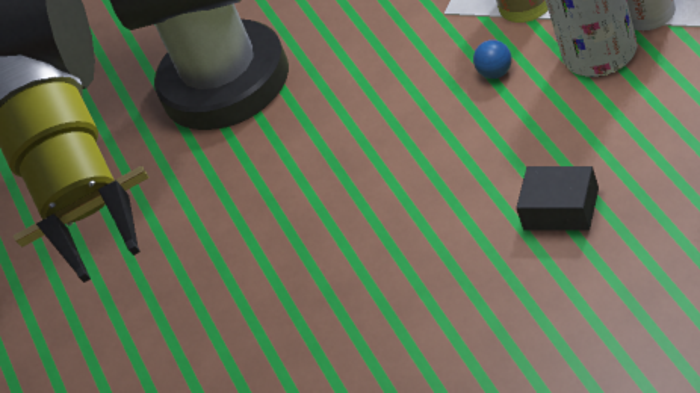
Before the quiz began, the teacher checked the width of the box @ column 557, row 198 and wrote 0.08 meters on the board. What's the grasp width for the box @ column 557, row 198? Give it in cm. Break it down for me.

True size = 8.0 cm (given)
There's nothing to calculate: the width is 8.0 cm.
